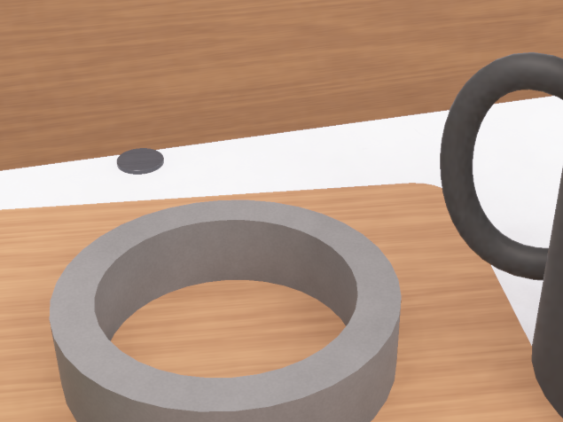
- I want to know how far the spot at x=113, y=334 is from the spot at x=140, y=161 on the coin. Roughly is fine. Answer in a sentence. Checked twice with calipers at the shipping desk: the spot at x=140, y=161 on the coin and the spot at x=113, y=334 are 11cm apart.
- You said it's 11cm.
